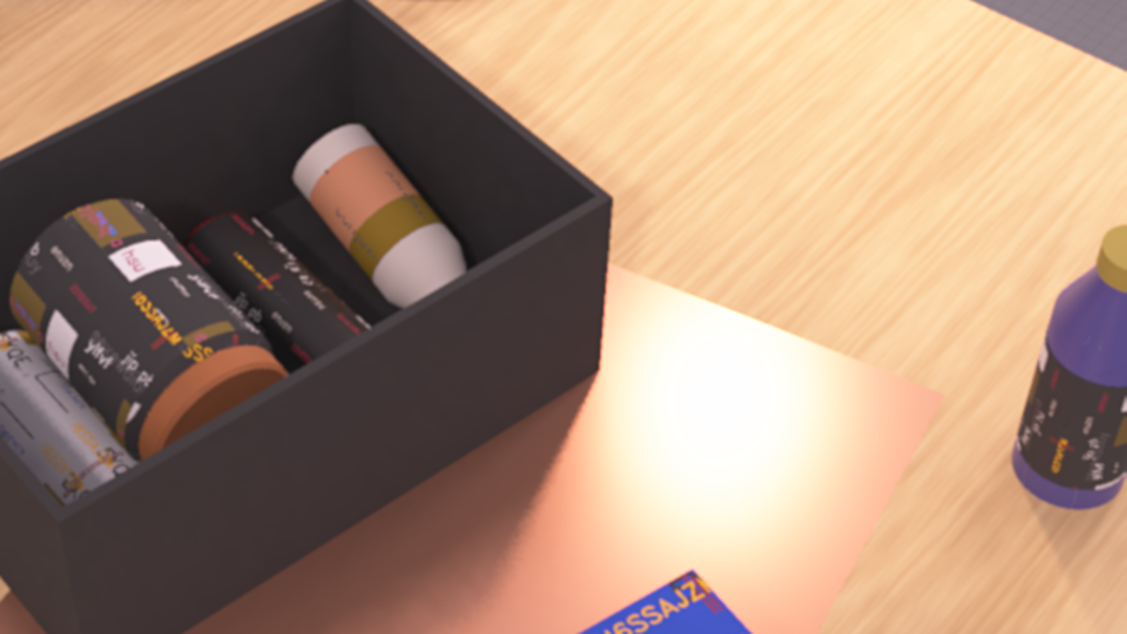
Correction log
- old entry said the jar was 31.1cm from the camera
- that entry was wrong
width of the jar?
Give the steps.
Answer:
Distance from the camera ≈ 98.6 cm
Edge pixels: (70, 382), (203, 271)
Size in pixels = sqrt((203 - 70)^2 + (382 - 271)^2) = 173 px
Focal length ≈ 2200 px
Real size = distance from the camera * size in pixels / focal length = 98.6 * 173 / 2200 = 7.8 cm
